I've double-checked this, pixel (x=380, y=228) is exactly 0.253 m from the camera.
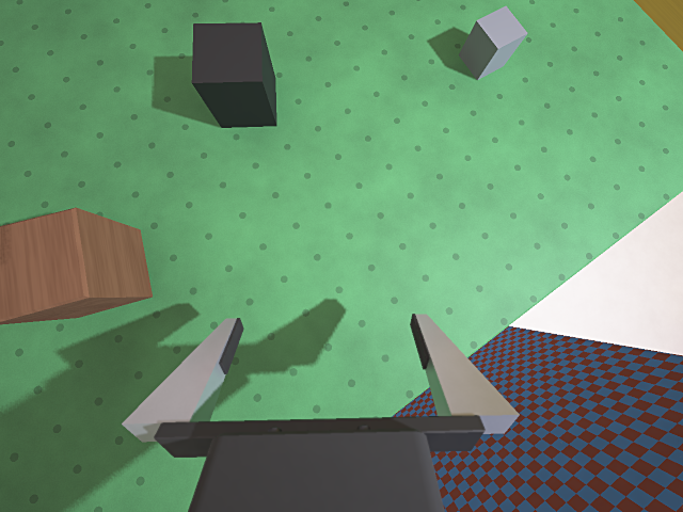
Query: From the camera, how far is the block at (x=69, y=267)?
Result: 0.174 m.
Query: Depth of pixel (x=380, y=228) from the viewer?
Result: 0.253 m.
